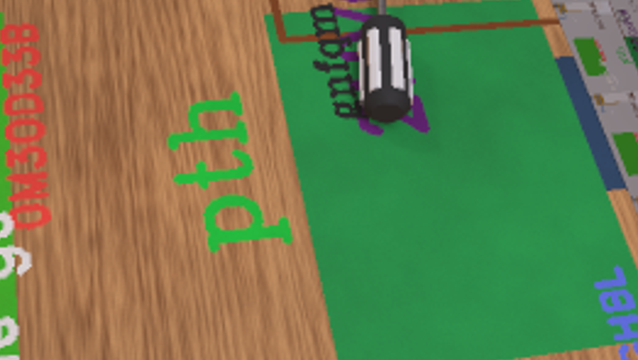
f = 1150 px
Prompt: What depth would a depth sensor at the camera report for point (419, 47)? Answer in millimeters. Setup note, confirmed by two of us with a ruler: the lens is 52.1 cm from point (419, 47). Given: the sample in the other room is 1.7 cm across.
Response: 521 mm

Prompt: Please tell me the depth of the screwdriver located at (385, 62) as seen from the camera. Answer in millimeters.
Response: 486 mm

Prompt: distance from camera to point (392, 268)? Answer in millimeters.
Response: 453 mm

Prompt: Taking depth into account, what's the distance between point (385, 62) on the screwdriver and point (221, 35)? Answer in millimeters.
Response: 78 mm

